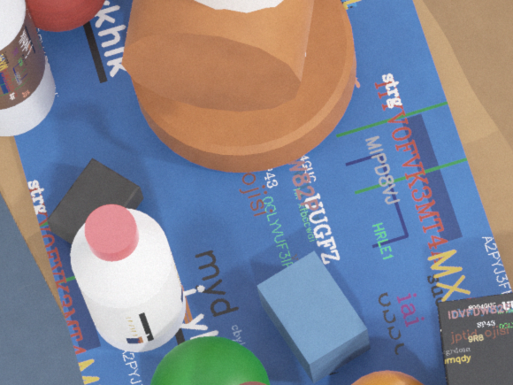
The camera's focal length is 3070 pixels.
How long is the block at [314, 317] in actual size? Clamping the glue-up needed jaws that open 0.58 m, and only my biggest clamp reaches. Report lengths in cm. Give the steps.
Depth: about 183.2 cm
Edges: (283, 270), (345, 363)
Apparent size = sqrt((345 - 283)^2 + (363 - 270)^2) = 112 px
Real size = depth * apparent size / focal length = 183.2 * 112 / 3070 = 6.7 cm
